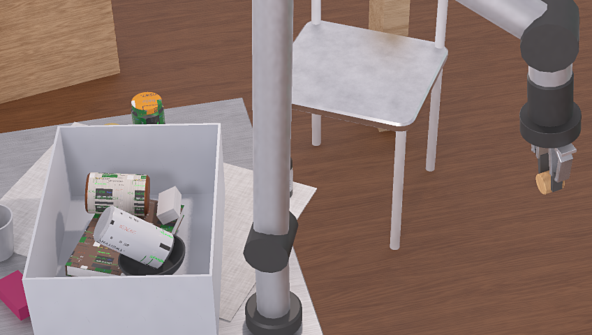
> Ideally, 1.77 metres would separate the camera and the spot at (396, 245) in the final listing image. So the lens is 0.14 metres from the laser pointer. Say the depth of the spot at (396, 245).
Around 3.42 metres.
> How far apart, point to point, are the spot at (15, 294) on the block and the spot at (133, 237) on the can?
Around 0.26 metres.
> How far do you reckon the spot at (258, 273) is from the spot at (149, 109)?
Around 0.5 metres.
